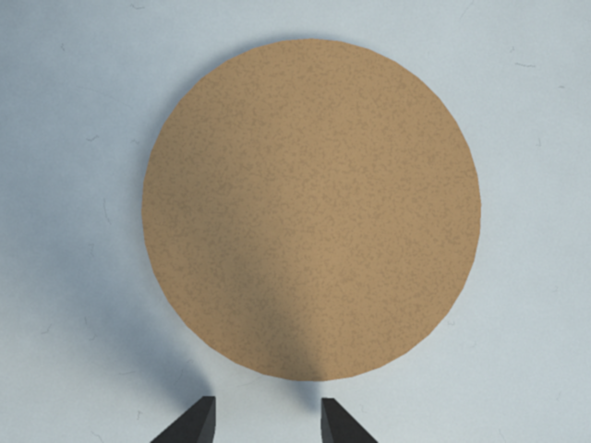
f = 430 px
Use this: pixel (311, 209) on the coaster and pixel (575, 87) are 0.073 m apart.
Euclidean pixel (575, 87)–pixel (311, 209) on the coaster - 0.073 m
